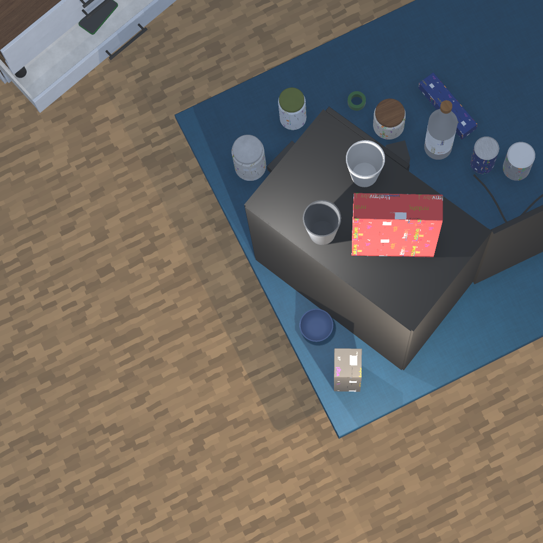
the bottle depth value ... 3.65 meters
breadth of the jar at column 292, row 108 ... 0.07 meters
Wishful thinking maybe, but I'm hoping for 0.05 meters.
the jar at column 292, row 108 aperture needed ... 0.07 meters
